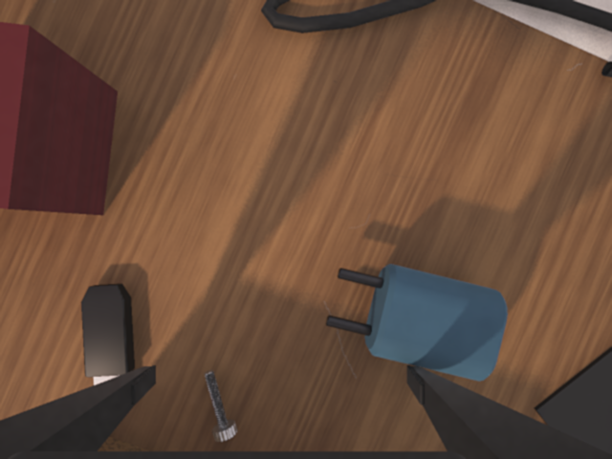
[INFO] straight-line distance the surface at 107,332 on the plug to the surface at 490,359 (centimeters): 14.6
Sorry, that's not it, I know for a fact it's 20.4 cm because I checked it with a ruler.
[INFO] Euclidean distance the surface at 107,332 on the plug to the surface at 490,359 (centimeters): 20.4
